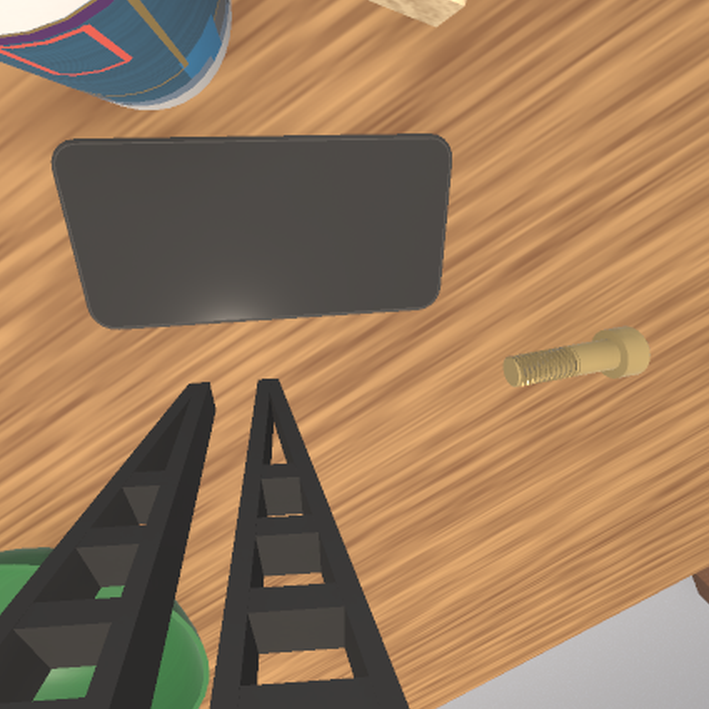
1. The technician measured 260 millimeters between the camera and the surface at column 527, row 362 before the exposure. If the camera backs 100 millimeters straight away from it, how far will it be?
It works out to 360 millimeters.
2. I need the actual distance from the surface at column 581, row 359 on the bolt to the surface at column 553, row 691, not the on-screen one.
3340 millimeters
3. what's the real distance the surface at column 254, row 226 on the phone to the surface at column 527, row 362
Straight line: 175 millimeters.
